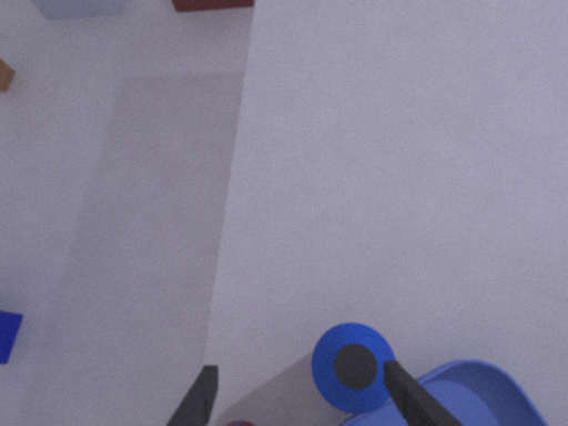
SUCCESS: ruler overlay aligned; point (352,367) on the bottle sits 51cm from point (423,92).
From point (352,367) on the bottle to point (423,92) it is 51cm.
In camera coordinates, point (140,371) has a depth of 161cm.
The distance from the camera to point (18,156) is 221cm.
